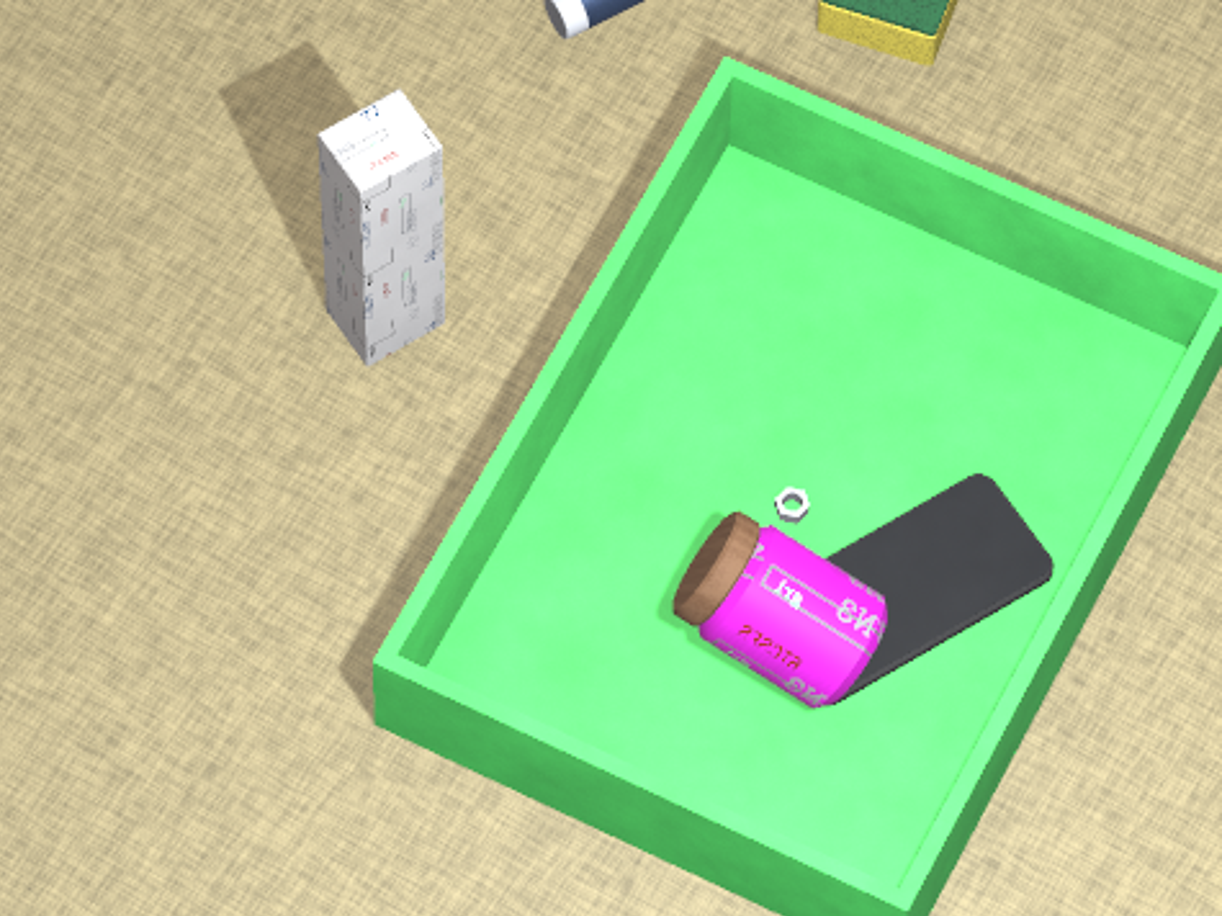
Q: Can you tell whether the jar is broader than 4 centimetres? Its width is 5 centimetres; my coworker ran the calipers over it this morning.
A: Yes.
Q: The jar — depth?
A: 257 centimetres.
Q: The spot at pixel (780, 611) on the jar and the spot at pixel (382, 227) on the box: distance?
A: 21 centimetres.
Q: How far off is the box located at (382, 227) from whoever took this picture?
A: 260 centimetres.
